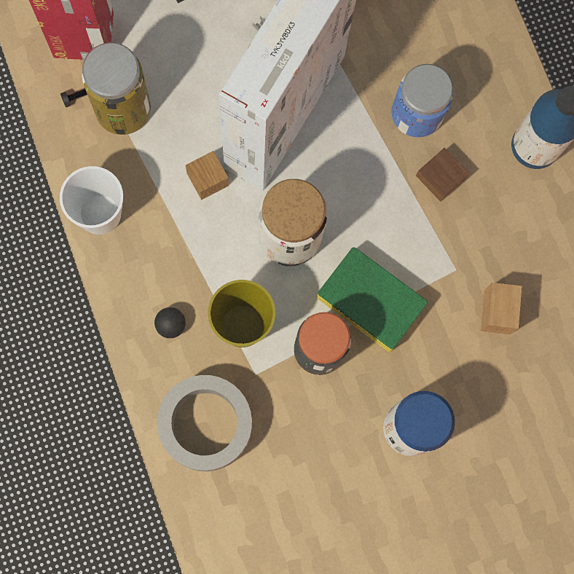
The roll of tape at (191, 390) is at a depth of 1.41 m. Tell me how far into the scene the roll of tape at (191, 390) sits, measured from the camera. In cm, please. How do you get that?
Depth: about 141.0 cm (given)
Answer: 141.0 cm
